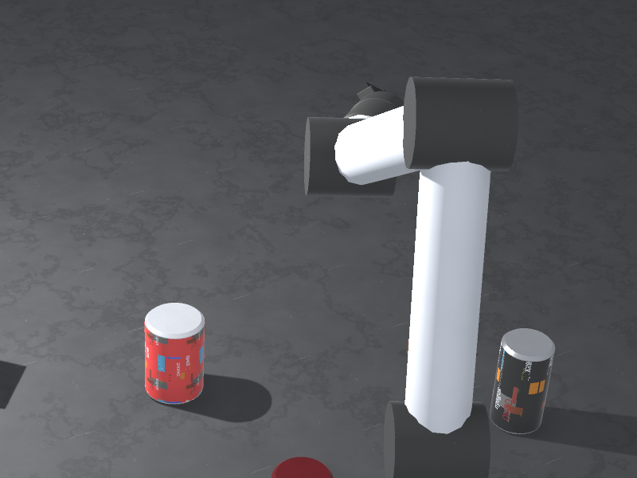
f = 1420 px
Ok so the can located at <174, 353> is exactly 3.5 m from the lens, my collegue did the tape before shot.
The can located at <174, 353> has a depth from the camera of 3.5 m.
